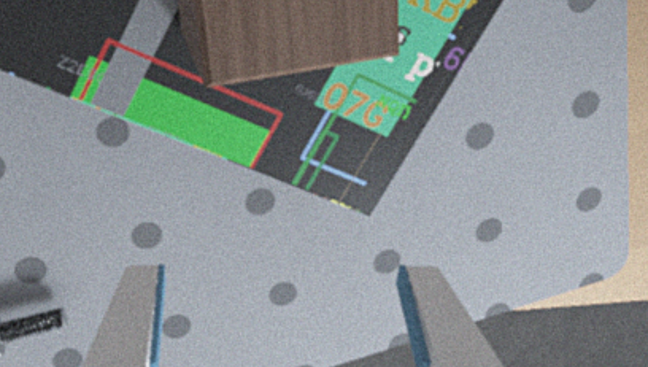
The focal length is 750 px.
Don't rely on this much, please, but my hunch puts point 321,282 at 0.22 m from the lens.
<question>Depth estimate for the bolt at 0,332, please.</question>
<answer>around 0.259 m</answer>
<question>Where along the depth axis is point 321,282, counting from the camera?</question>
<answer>around 0.301 m</answer>
